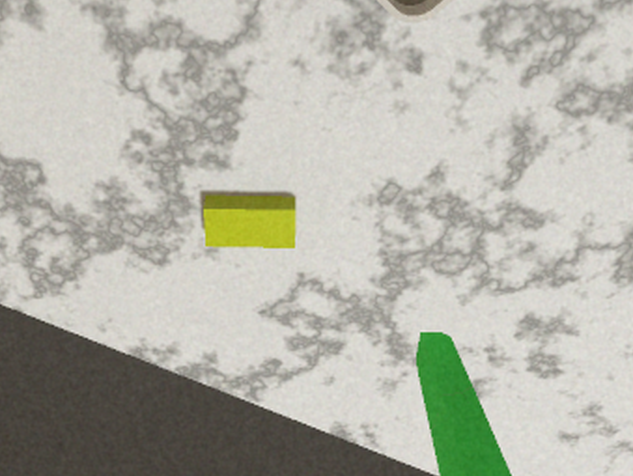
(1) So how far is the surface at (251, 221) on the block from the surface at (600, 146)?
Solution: 220 mm
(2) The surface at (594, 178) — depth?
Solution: 494 mm
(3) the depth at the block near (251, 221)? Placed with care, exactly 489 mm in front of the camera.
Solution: 489 mm
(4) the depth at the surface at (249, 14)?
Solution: 421 mm
